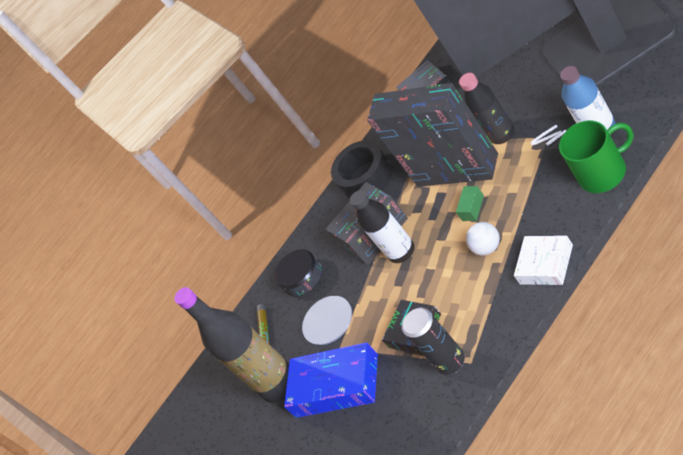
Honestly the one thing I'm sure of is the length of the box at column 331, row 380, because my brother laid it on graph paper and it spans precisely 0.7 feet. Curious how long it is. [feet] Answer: 0.7 feet
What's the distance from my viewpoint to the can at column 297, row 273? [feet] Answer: 10.4 feet
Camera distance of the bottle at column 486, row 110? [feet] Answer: 10.1 feet
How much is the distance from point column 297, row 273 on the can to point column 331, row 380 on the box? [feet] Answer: 1.2 feet
